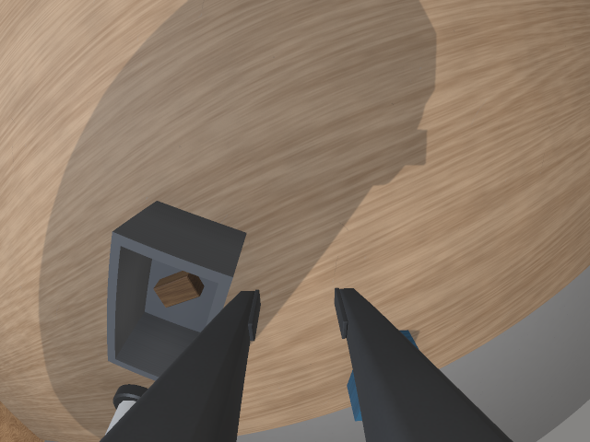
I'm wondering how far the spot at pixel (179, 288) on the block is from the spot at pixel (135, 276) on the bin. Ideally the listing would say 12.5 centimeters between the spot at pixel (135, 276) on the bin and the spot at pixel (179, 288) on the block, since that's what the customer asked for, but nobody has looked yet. 4 centimeters
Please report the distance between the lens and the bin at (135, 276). 20.2 centimeters
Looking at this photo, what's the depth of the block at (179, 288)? 22.7 centimeters
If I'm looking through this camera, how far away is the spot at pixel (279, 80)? 19.9 centimeters
